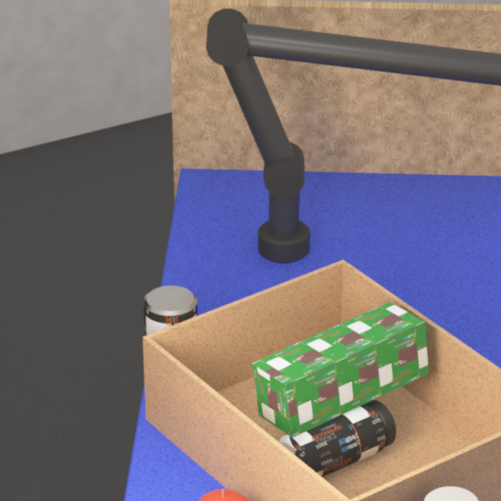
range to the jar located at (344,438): 2.59 m
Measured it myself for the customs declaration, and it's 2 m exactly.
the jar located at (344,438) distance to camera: 2 m
